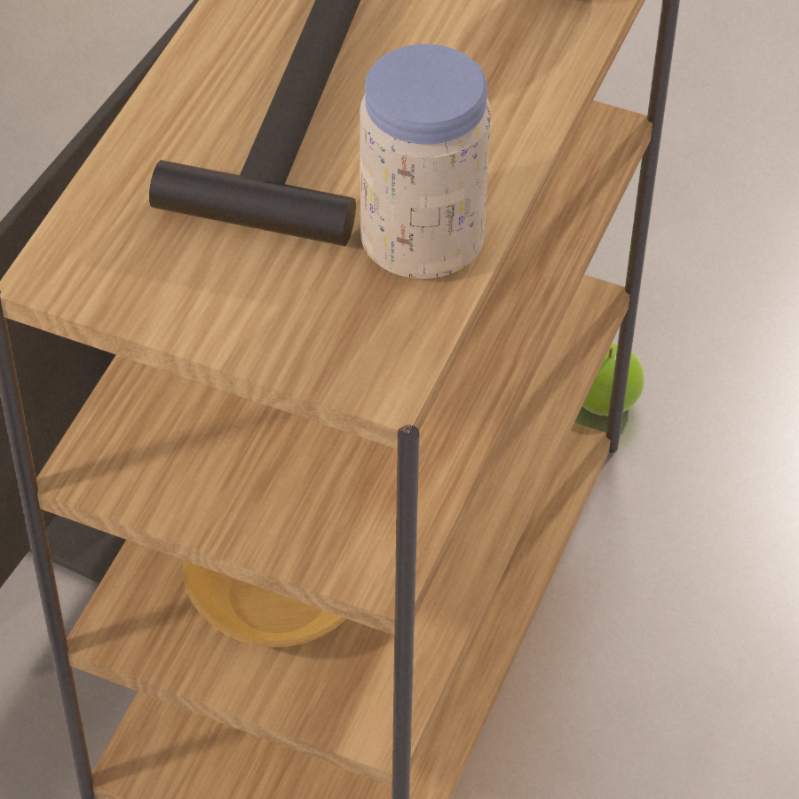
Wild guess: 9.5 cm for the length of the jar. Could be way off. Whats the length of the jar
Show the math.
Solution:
Distance ≈ 119.3 cm
Edge pixels: (425, 43), (425, 278)
Apparent size = 278 − 43 = 235 px
Focal length ≈ 2280 px
True size = distance × apparent size / focal length = 119.3 × 235 / 2280 = 12.3 cm
